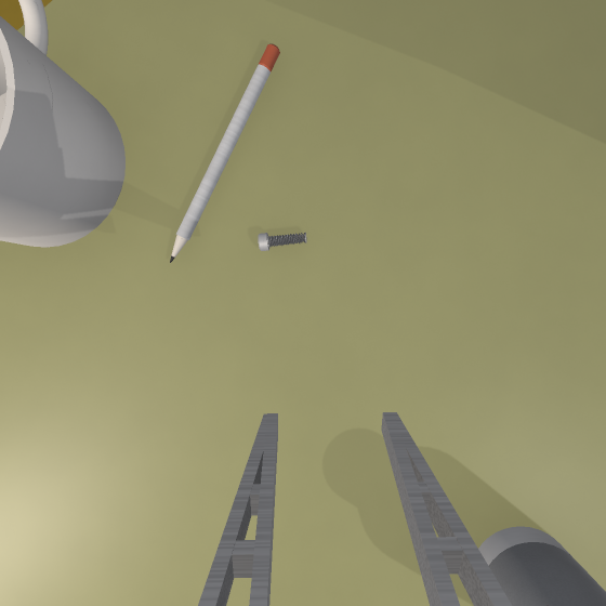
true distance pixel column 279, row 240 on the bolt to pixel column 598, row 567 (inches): 9.3
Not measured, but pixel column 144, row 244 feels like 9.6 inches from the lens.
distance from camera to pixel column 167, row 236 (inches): 9.4
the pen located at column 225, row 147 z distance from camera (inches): 9.1
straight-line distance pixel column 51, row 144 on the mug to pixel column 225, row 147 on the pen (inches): 3.2
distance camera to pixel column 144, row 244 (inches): 9.5
